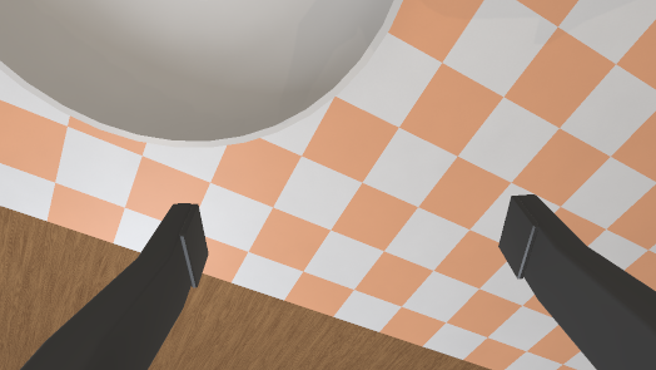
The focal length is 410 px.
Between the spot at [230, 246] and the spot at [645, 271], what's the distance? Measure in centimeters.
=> ~27.5 centimetres
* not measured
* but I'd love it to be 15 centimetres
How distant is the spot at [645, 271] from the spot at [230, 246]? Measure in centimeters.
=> ~27.5 centimetres
